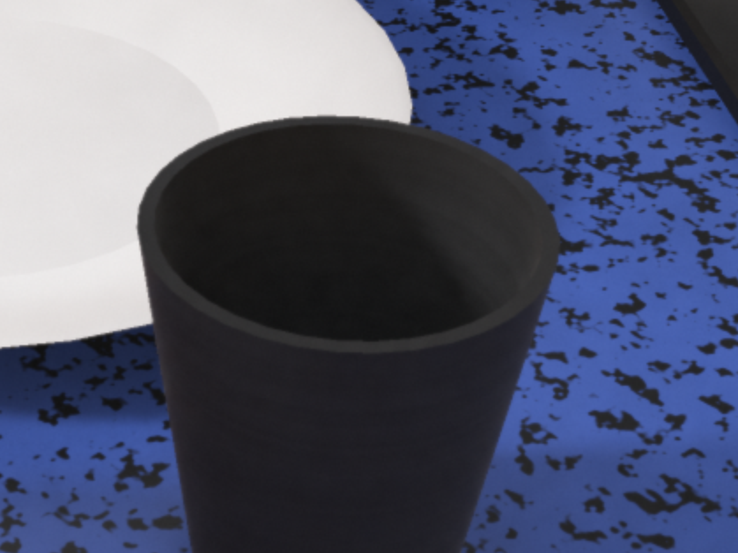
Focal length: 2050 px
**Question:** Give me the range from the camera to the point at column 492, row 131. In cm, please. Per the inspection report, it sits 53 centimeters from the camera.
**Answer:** 53

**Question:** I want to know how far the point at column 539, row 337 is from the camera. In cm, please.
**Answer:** 45.9

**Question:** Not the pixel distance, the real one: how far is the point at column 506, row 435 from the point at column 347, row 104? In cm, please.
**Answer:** 11.2

